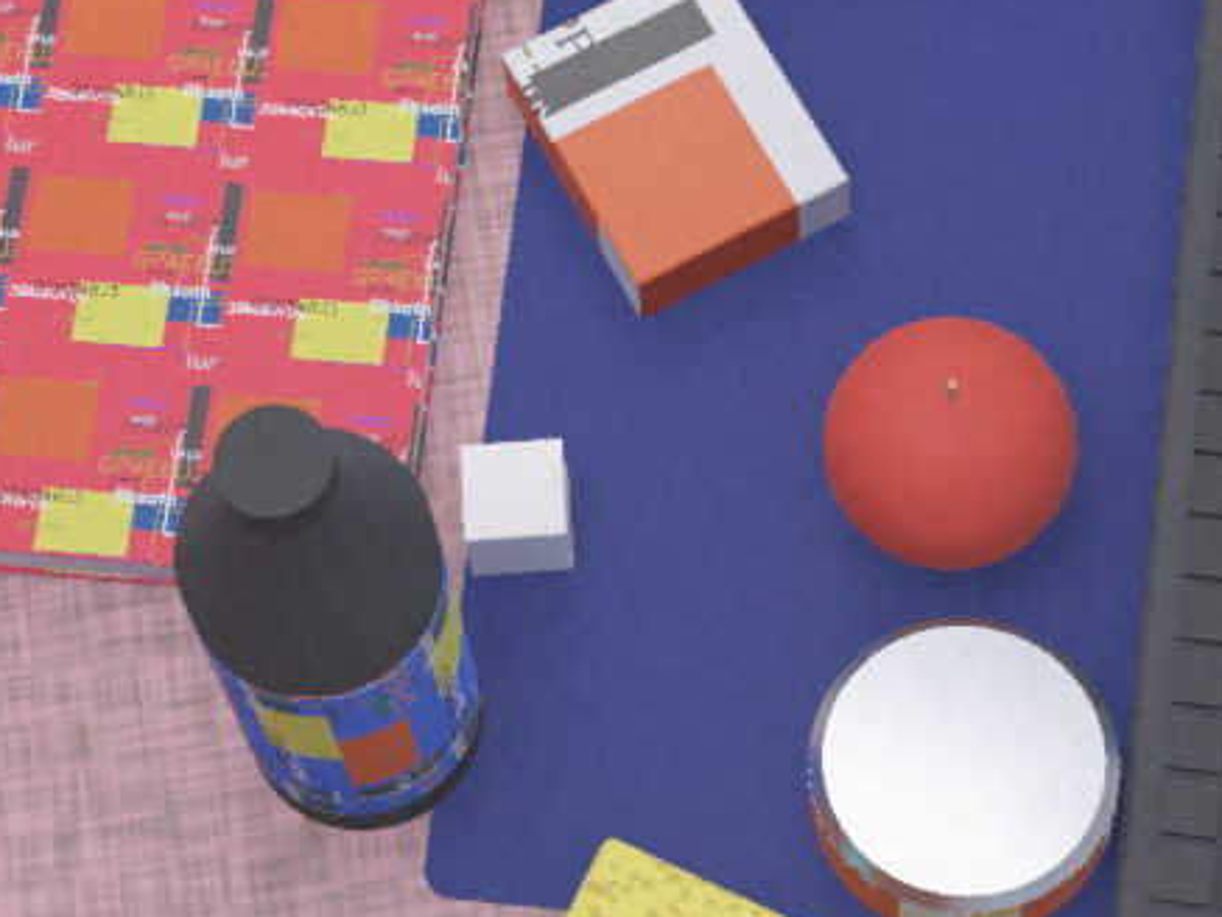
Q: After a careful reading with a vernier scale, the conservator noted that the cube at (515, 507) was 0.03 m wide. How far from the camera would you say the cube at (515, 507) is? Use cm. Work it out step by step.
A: True size = 3.0 cm (your figure)
Opposite edges: (466, 510), (569, 503)
Size in pixels = sqrt((569 - 466)**2 + (510 - 503)**2) = 103 px
Focal length ~ 4000 px
Depth = focal length * true size / size in pixels = 4000 * 3.0 / 103 = 116.5 cm
